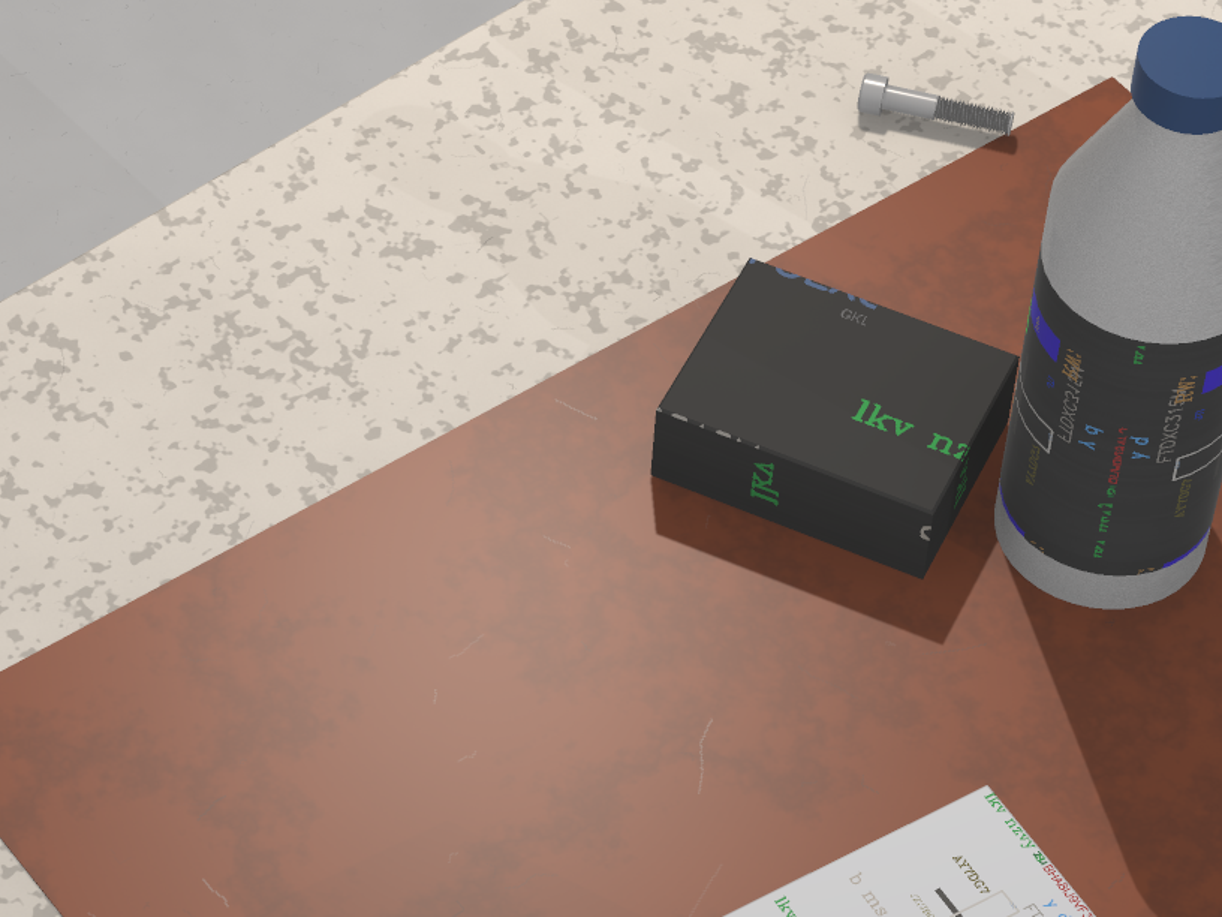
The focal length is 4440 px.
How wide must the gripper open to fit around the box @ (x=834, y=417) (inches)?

~3.5 in

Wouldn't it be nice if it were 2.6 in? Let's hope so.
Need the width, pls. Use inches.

~3.5 in

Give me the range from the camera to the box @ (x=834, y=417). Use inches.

~49.4 in

